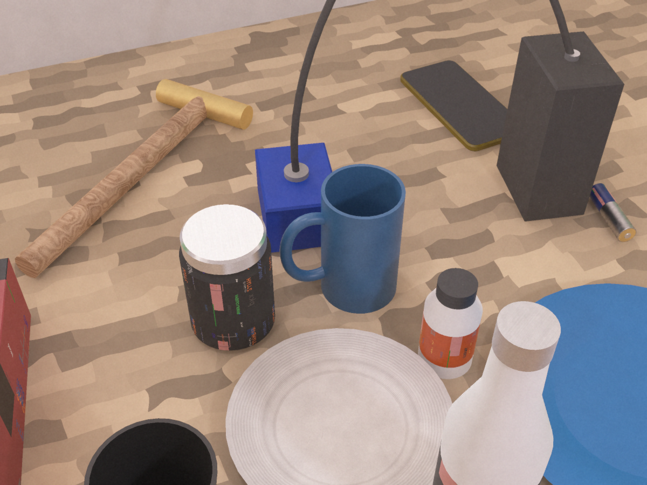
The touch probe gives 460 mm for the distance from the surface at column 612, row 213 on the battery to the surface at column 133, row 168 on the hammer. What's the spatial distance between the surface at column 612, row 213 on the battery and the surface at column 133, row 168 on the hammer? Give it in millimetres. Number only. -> 460
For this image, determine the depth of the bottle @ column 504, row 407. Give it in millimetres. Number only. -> 408
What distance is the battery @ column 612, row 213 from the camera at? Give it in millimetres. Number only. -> 757
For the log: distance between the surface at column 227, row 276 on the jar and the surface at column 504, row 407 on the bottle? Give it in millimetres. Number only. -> 257
